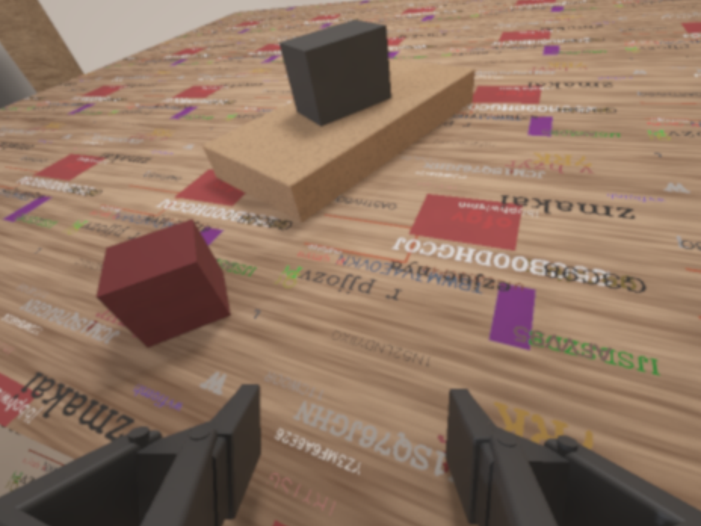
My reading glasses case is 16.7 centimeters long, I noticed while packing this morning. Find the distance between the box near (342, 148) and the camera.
Approx. 23.5 centimeters
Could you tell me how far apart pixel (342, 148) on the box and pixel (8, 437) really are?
Approx. 20.3 centimeters
